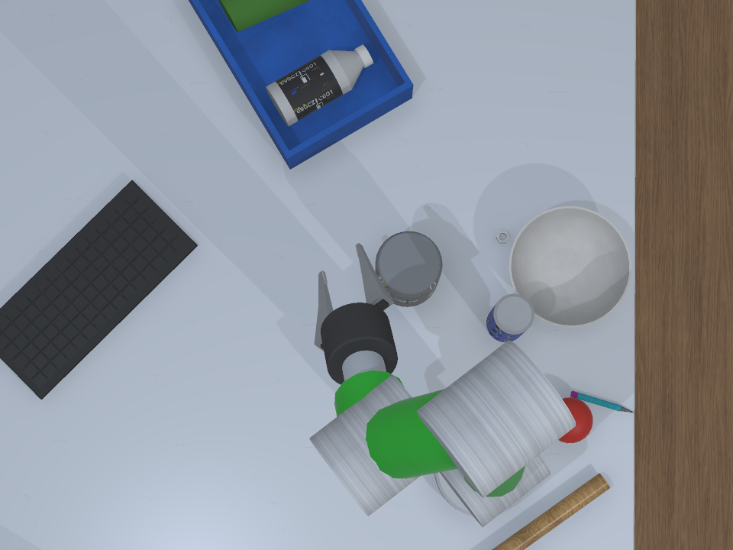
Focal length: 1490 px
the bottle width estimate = 0.06 meters
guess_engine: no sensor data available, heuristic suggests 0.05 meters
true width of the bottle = 0.06 meters
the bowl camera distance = 2.06 meters
